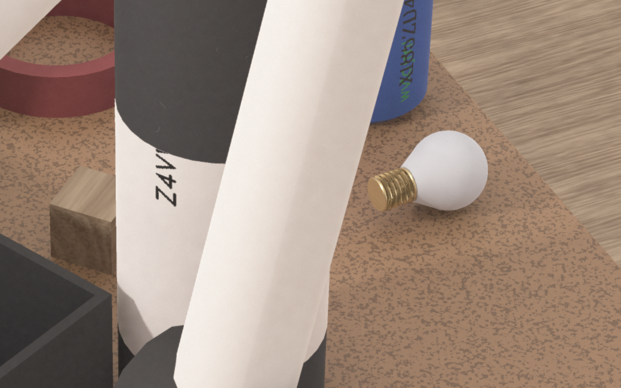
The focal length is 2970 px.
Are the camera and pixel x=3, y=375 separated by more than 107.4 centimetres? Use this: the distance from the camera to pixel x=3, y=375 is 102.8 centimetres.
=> no
